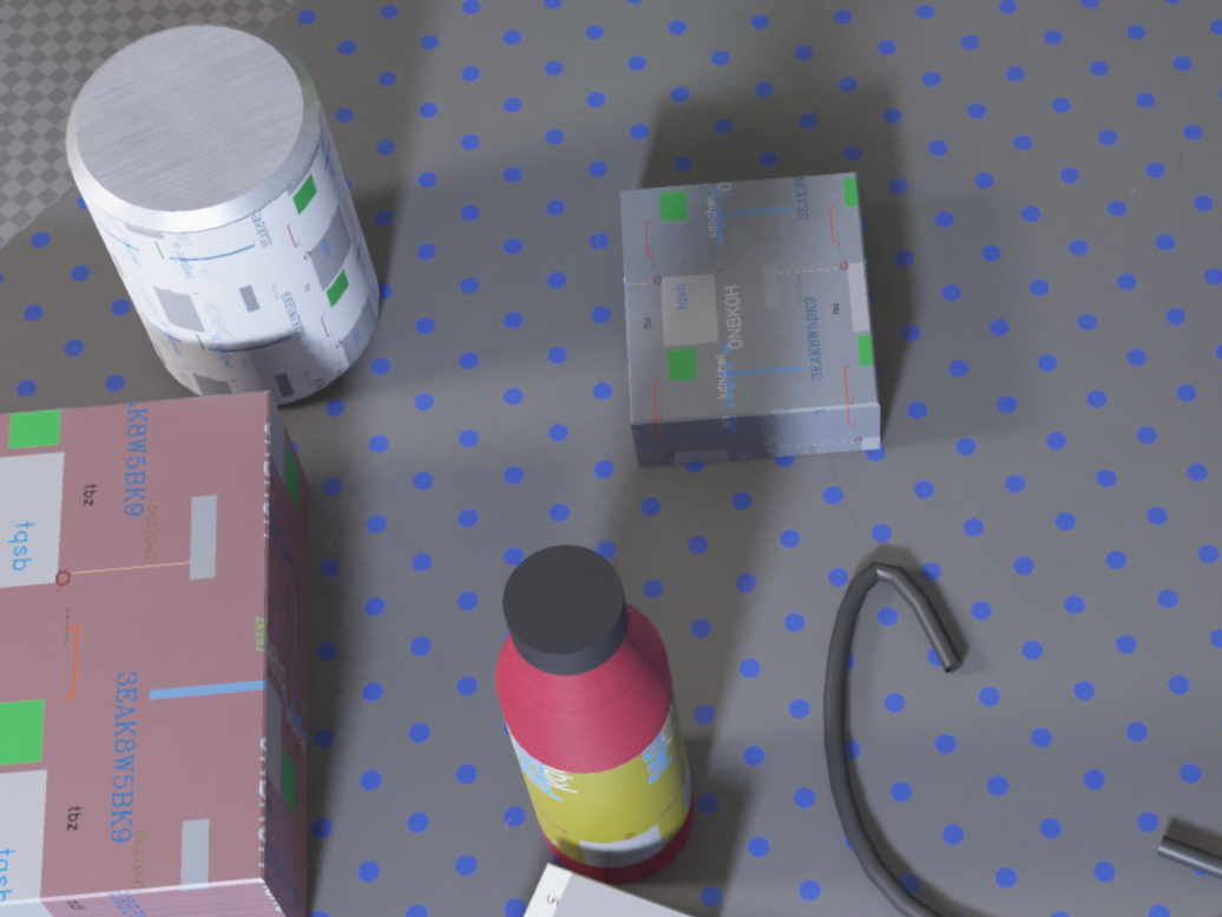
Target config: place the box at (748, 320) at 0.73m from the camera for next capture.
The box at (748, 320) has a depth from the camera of 0.842m.
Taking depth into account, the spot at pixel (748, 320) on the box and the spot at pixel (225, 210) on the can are 0.166m apart.
